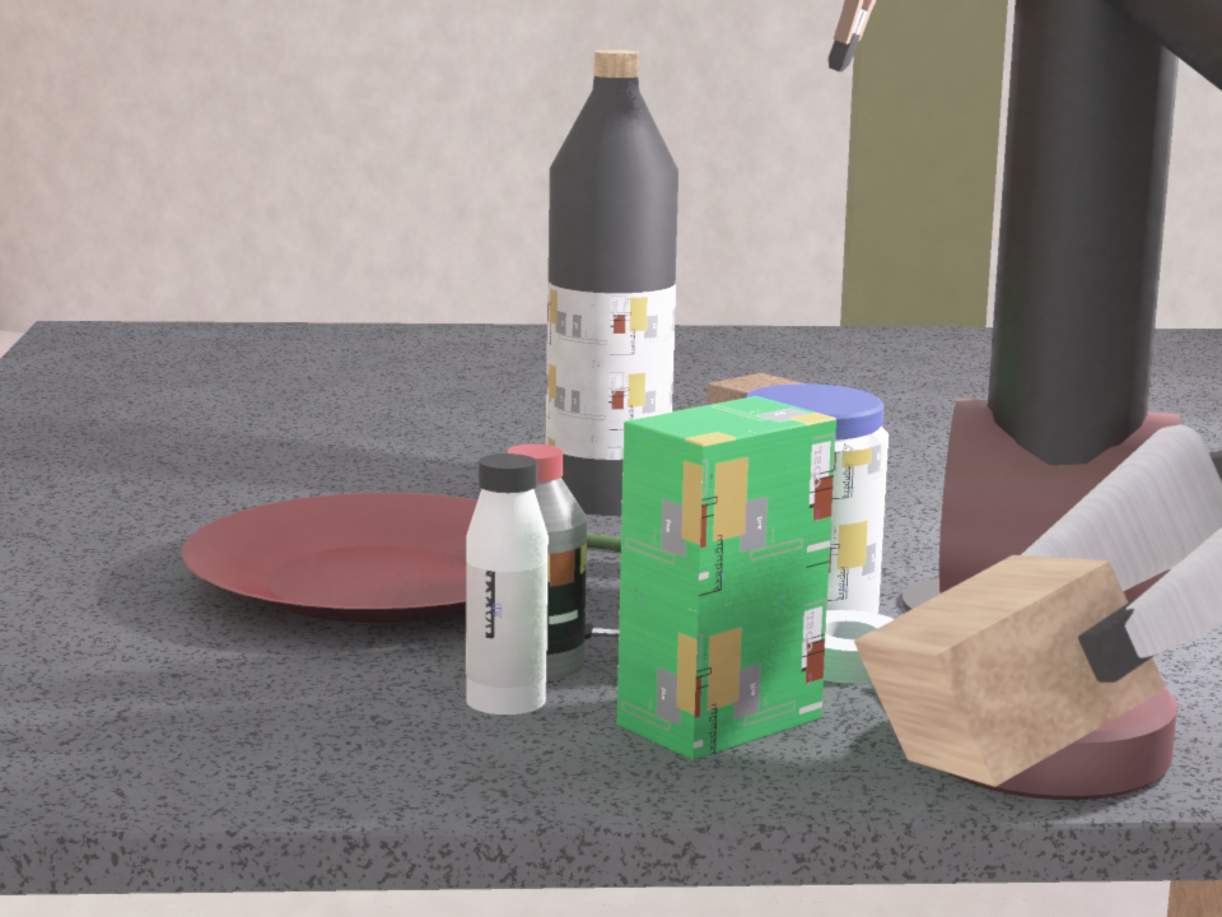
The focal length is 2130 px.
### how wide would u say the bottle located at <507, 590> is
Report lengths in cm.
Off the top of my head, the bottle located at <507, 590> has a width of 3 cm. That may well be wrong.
4.1 centimeters.

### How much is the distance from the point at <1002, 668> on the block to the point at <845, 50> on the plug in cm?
91.6 centimeters.

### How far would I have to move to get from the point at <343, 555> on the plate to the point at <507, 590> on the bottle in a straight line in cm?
28.5 centimeters.

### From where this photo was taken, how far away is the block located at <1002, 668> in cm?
49.7 centimeters.

